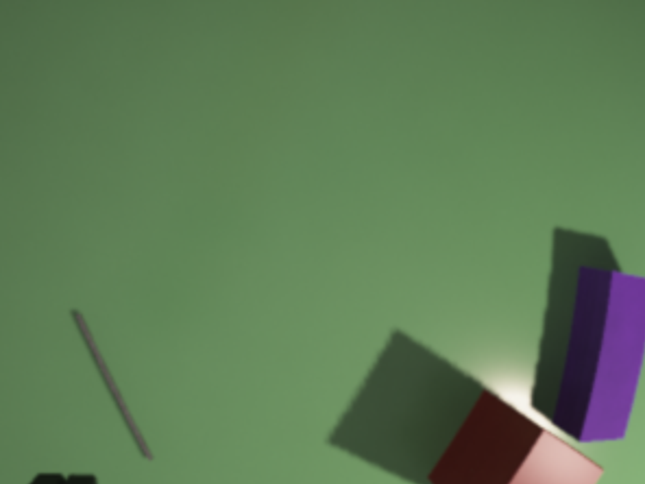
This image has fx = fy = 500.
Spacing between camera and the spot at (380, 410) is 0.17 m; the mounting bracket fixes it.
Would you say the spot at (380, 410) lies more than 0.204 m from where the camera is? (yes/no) No.
